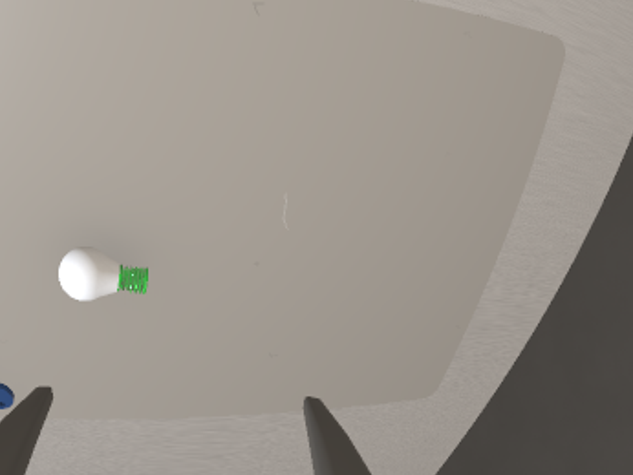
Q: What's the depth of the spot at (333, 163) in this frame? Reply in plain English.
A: 21.5 cm, roughly.
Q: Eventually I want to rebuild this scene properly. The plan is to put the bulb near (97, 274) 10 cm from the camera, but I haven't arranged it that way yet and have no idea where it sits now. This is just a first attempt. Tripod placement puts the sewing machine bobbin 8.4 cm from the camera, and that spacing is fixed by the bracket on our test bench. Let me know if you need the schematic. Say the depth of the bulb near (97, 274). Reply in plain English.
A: 19.1 cm.
